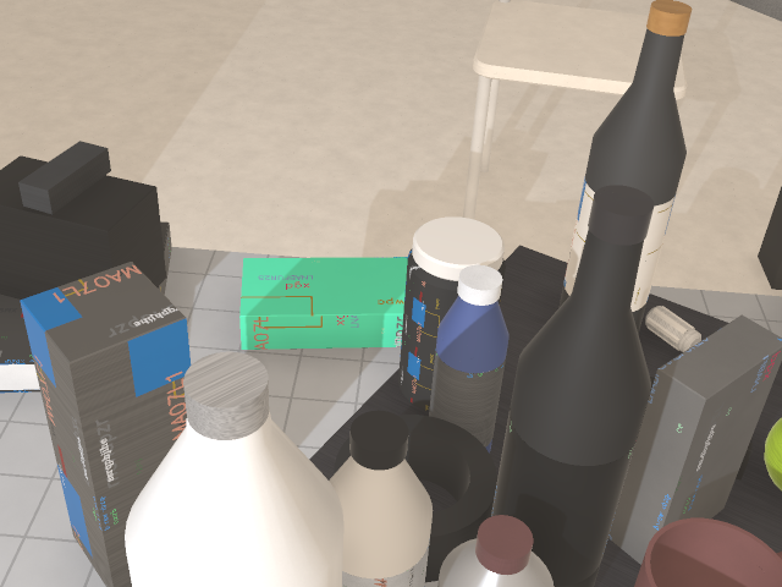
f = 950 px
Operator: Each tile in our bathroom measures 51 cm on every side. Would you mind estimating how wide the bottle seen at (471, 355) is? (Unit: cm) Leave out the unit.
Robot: 4.9
